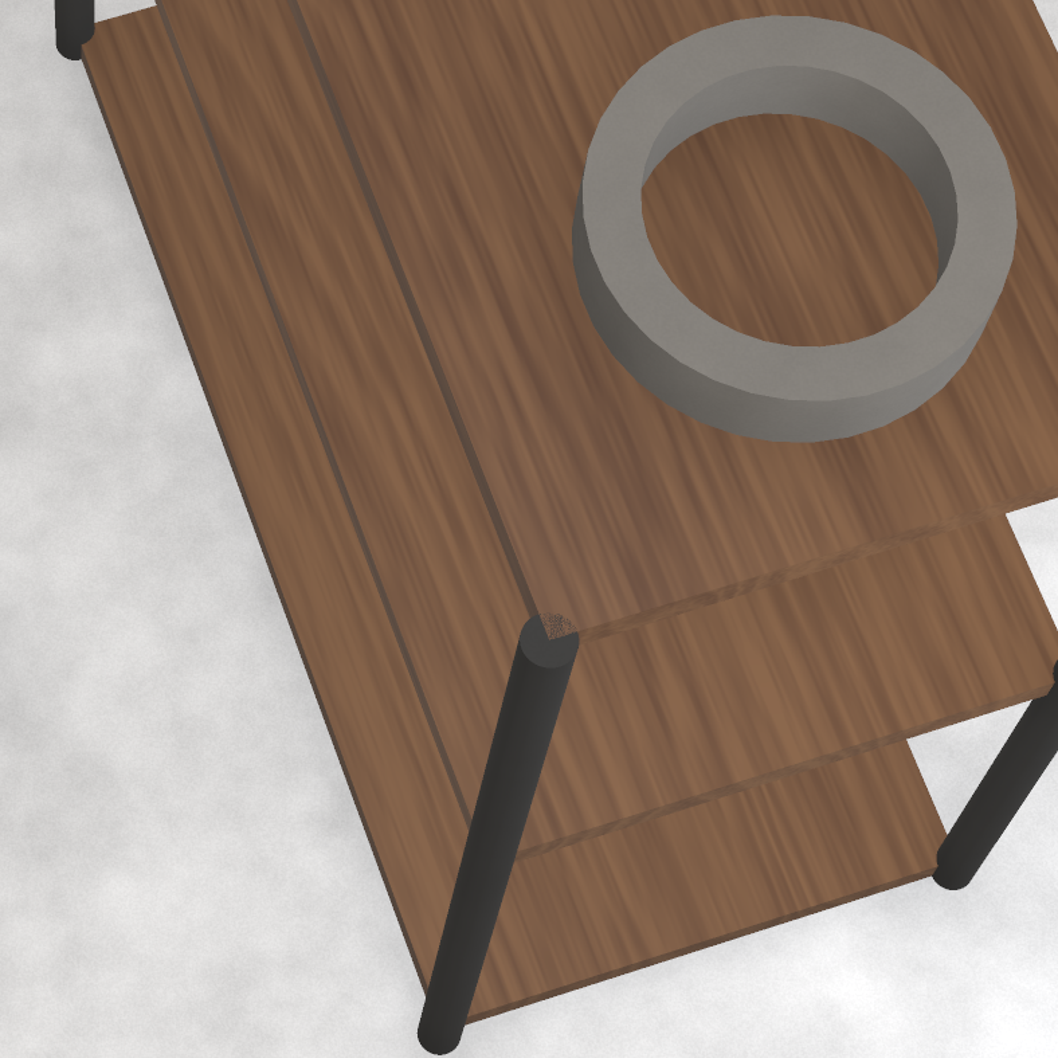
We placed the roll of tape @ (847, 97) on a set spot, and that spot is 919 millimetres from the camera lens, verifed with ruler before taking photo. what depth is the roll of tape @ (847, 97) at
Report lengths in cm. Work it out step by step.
Distance = 91.9 cm (from the question)
There's nothing to calculate: the depth is 91.9 cm.
